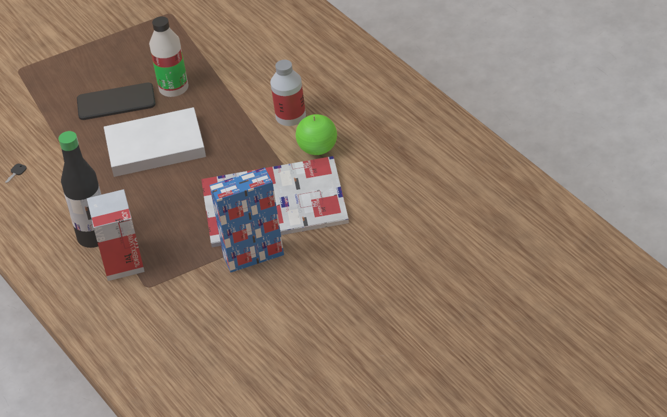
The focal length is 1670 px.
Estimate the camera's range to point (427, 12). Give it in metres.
4.42 m

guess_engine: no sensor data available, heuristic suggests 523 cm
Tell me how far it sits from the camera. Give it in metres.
4.42 m

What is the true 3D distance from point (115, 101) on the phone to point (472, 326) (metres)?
0.88 m

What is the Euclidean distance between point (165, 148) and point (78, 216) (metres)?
0.25 m

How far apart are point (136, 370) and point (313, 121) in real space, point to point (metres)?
0.58 m

